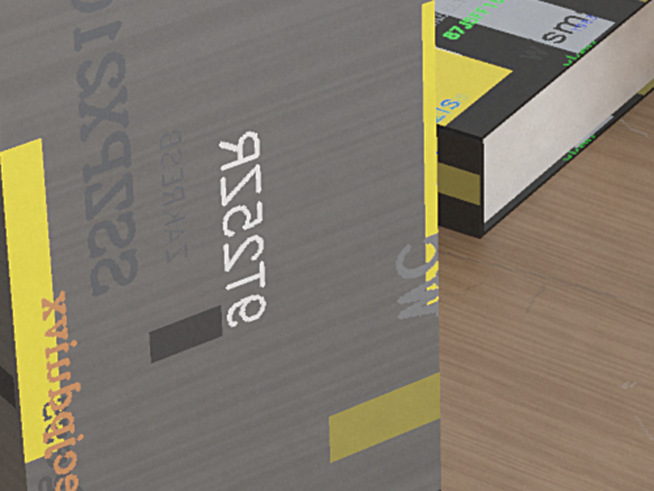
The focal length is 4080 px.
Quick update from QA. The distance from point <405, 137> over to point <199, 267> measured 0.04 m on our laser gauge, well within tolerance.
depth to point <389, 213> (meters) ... 0.65
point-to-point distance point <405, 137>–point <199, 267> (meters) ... 0.04
